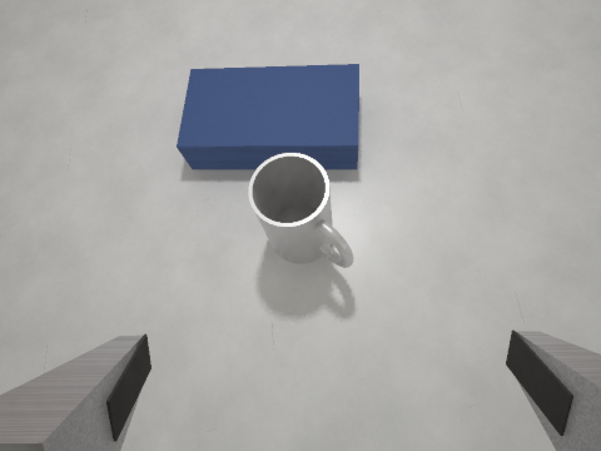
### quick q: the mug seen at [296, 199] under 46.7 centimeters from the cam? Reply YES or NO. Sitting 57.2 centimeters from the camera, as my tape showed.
NO.

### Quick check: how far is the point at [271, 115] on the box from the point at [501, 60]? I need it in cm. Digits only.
37

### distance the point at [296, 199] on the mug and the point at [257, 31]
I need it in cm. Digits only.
33.9

